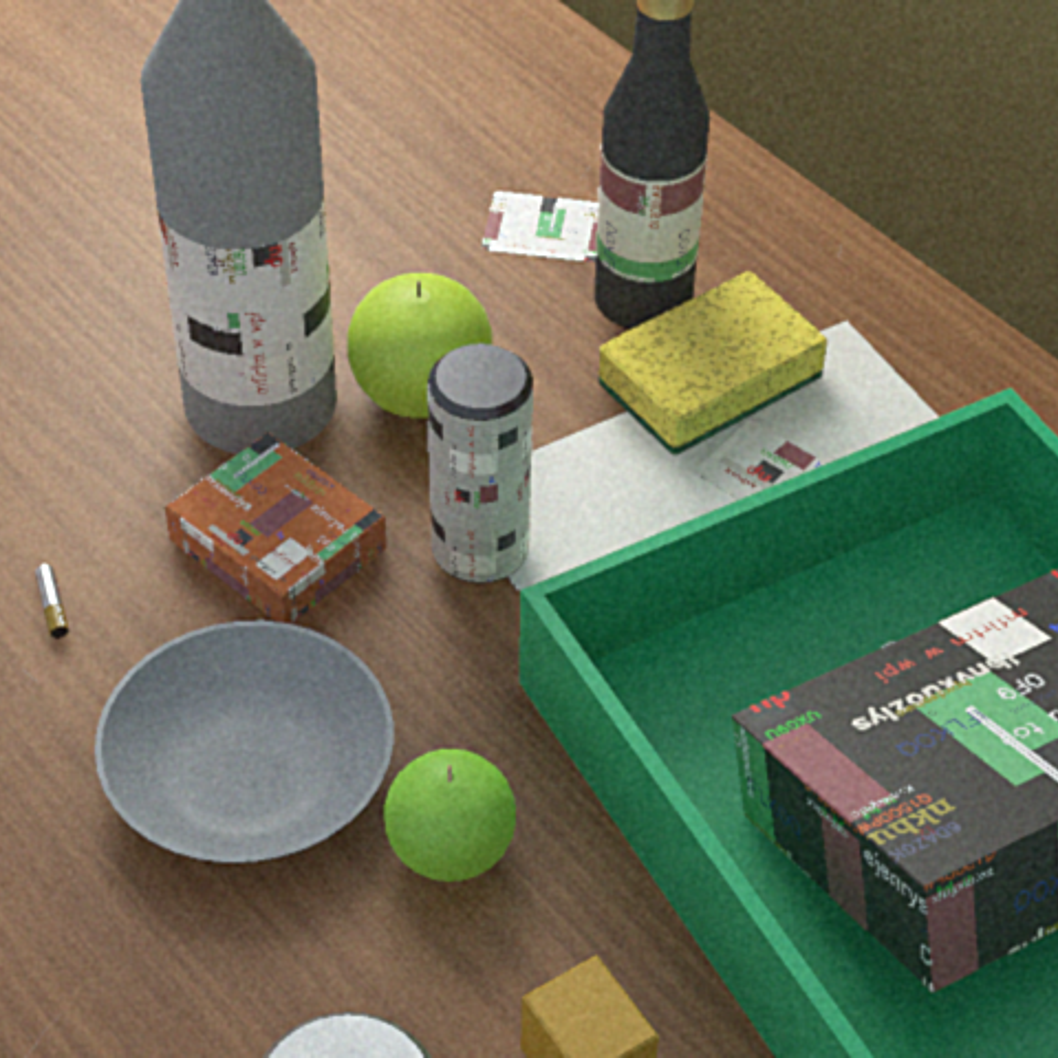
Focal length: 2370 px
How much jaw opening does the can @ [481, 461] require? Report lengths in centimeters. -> 5.1
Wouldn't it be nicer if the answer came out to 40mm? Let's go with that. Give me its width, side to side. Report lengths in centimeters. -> 5.1
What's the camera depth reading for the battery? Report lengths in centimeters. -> 124.6
